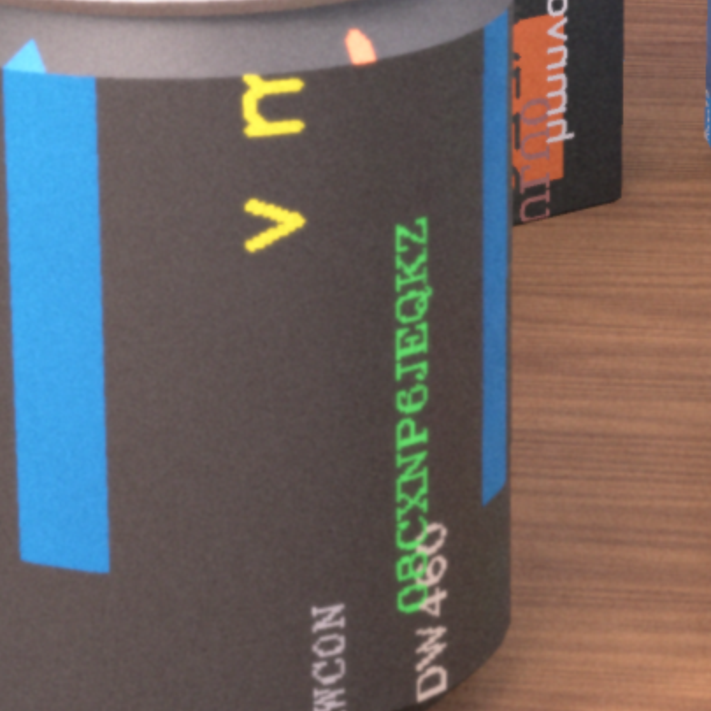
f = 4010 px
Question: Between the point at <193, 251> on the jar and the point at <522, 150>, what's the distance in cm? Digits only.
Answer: 20.5

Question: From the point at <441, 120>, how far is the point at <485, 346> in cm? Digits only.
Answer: 2.8

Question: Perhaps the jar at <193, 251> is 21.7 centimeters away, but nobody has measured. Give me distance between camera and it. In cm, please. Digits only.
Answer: 39.4

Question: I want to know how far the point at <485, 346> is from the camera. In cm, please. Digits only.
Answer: 41.8

